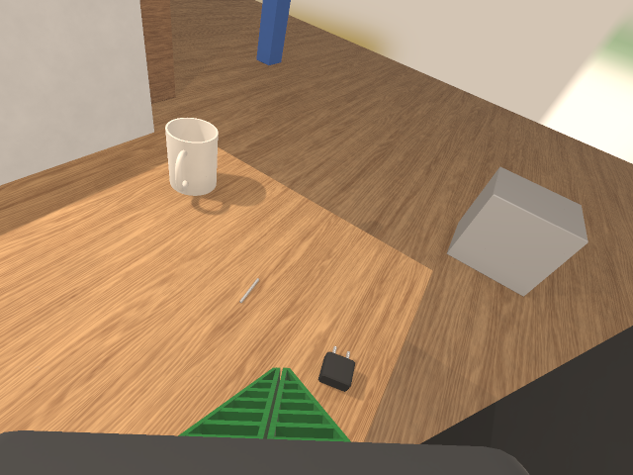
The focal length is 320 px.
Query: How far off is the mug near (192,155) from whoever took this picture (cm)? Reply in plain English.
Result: Roughly 53.2 cm from the viewpoint.
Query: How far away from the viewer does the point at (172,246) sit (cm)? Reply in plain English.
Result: It's about 49.9 cm away.
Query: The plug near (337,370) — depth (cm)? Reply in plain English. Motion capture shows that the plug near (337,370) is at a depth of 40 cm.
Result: I'll go with the given 40 cm.
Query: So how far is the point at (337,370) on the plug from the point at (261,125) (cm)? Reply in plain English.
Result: I get 205.6 cm.
